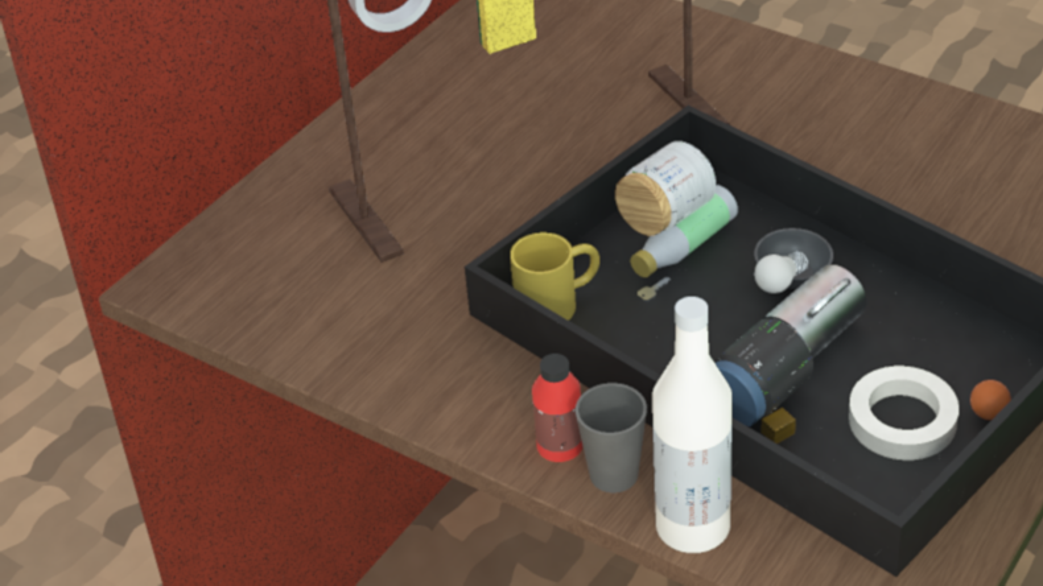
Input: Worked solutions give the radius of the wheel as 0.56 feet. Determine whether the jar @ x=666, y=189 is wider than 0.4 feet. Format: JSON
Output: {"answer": false}
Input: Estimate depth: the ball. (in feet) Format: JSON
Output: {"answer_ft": 6.4}
